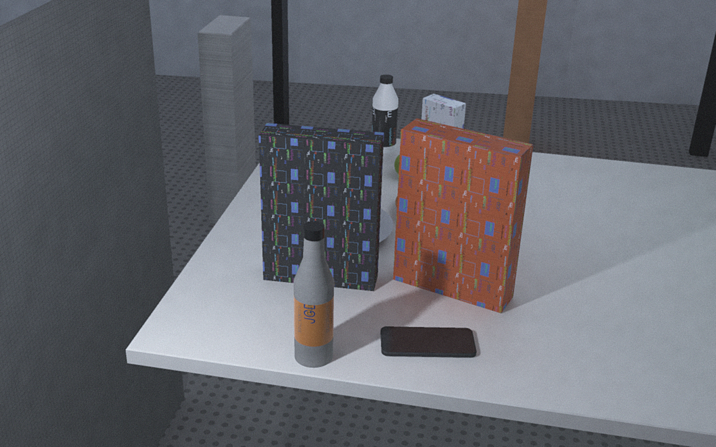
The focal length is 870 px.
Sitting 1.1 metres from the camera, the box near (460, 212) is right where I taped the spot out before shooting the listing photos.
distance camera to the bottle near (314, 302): 0.98 metres
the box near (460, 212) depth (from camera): 1.1 metres
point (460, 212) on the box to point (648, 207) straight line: 0.46 metres
